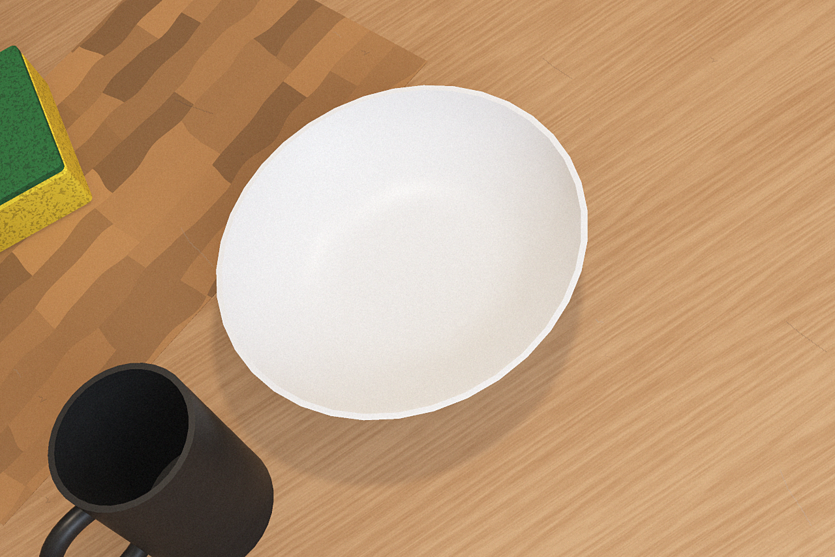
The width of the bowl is 0.184 m.
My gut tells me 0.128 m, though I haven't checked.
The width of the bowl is 0.184 m.
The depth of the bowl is 0.644 m.
